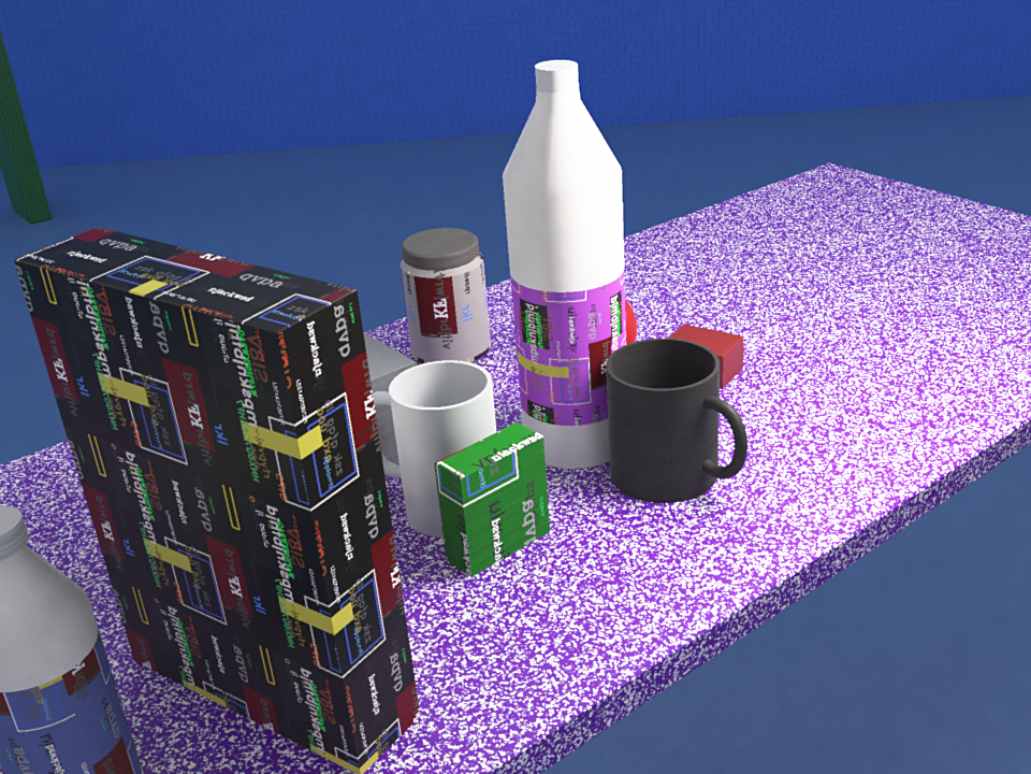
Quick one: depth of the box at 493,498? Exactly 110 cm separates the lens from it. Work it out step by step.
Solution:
Depth ≈ 110.0 cm (given)
So the depth is 110.0 cm.
